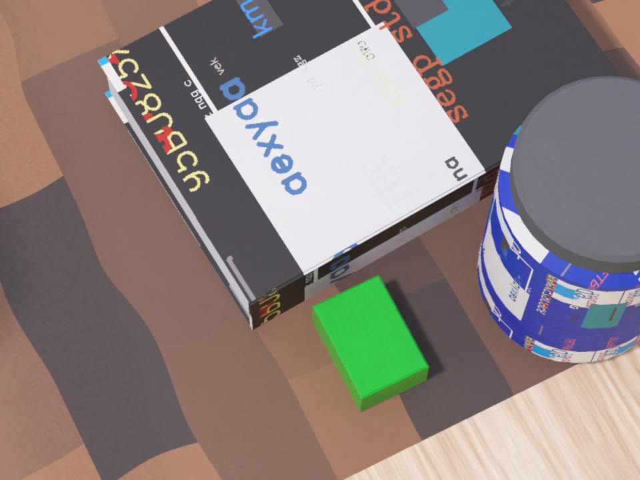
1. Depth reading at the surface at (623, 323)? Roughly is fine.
Roughly 72 cm from the viewpoint.
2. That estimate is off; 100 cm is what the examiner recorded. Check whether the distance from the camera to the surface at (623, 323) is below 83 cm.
no
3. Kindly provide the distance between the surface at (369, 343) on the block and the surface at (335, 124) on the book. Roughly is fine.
It comes to 13 cm.
